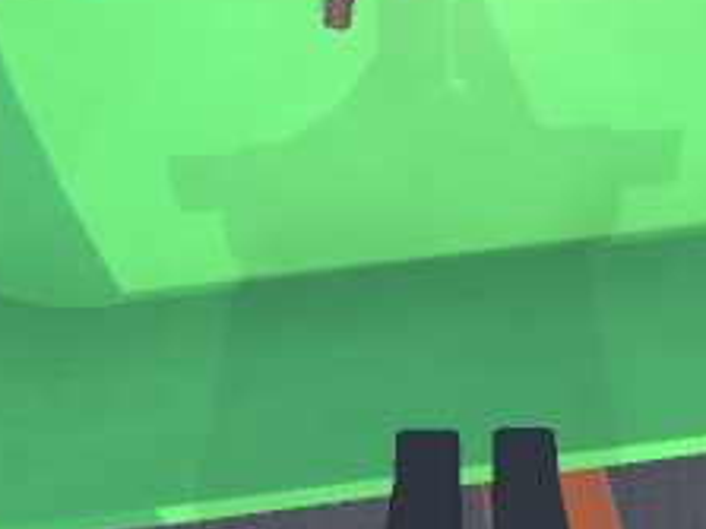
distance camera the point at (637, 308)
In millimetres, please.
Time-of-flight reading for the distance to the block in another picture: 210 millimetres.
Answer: 309 millimetres.
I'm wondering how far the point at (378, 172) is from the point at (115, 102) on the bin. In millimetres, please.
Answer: 81 millimetres.
